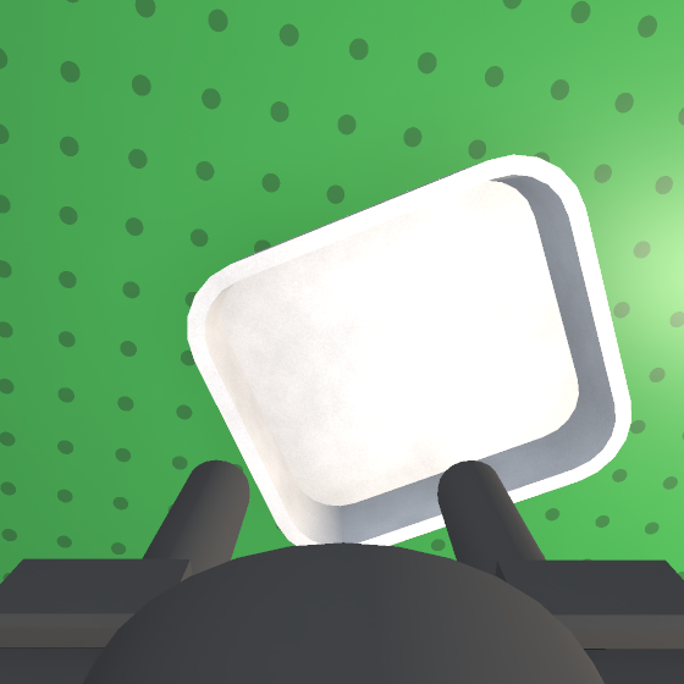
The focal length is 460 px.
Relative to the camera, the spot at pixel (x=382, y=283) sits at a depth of 200 millimetres.
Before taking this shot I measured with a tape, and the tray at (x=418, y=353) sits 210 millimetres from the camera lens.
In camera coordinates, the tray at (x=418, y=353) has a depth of 210 millimetres.
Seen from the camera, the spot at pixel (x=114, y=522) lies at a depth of 234 millimetres.
